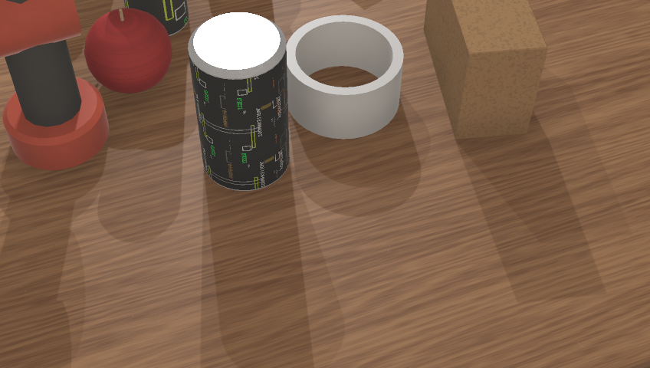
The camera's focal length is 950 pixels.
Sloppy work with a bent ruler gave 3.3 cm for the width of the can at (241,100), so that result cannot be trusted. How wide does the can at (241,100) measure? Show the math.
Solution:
Depth: about 65.5 cm
Endpoints: (195, 102), (287, 100)
Apparent size = sqrt((287 - 195)^2 + (102 - 100)^2) = 92 px
Physical size = depth * apparent size / focal length = 65.5 * 92 / 950 = 6.3 cm
